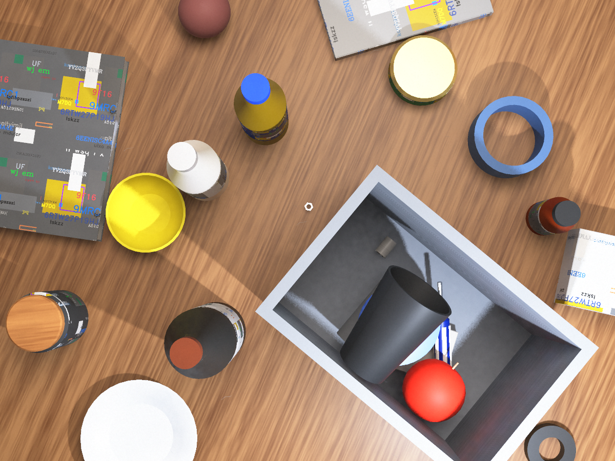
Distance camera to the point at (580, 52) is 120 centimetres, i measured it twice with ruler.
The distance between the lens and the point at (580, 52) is 120 centimetres.
